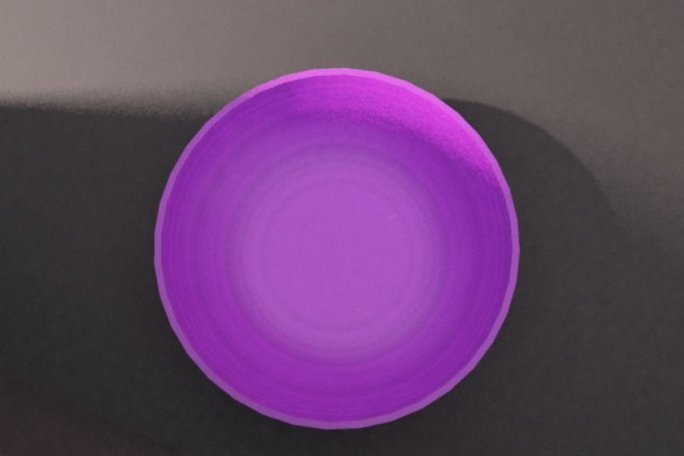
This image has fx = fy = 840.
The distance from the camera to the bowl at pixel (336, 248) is 410 mm.
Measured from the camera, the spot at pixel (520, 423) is 398 mm away.
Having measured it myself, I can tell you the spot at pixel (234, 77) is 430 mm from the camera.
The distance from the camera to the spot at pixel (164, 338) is 407 mm.
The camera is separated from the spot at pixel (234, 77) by 430 mm.
